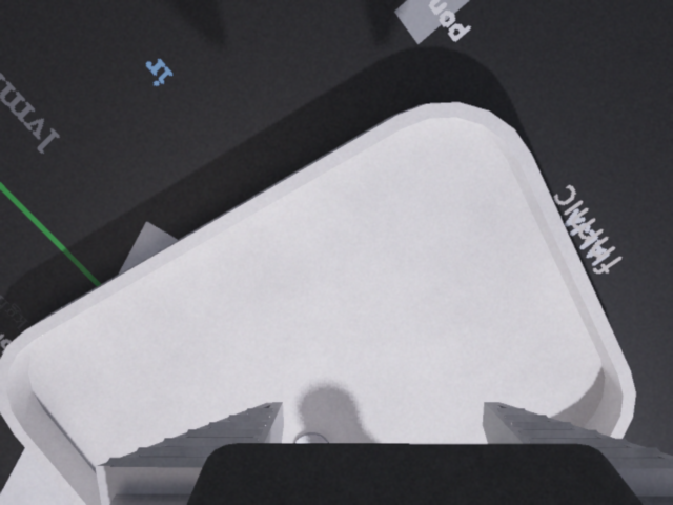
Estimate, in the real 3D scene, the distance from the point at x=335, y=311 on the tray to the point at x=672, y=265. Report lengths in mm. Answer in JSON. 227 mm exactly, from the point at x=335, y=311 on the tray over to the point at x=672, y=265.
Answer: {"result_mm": 227}
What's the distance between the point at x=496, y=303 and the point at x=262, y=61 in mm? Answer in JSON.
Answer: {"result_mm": 218}
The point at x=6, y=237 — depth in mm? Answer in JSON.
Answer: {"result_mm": 328}
